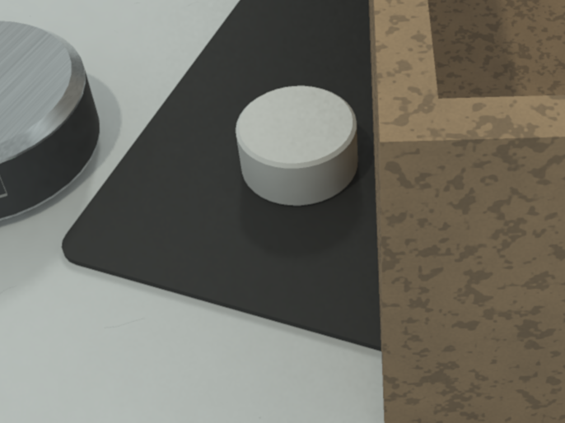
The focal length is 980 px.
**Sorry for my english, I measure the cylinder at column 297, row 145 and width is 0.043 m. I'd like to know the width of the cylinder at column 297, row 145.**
0.043 m.

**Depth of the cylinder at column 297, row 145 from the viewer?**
Roughly 0.354 m.

